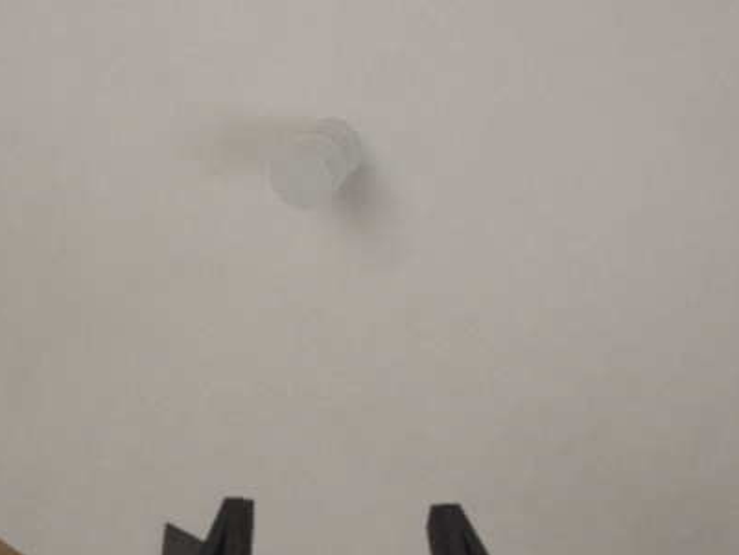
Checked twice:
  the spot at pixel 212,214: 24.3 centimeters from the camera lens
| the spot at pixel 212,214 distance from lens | 24.3 centimeters |
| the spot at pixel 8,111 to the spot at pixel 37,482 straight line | 21.5 centimeters |
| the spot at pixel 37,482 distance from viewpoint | 36.6 centimeters |
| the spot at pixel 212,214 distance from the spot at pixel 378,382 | 8.6 centimeters |
